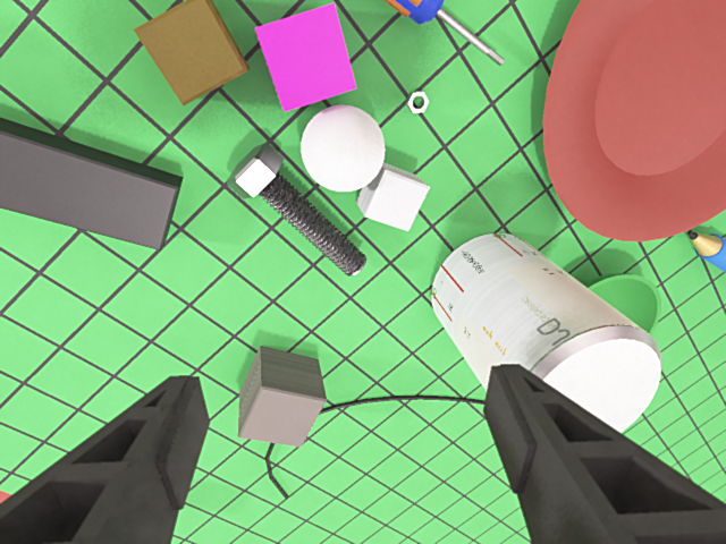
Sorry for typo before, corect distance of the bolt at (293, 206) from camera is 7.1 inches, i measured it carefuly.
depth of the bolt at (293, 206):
7.1 inches.
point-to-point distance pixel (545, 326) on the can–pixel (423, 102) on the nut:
4 inches.
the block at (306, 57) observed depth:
5.8 inches.
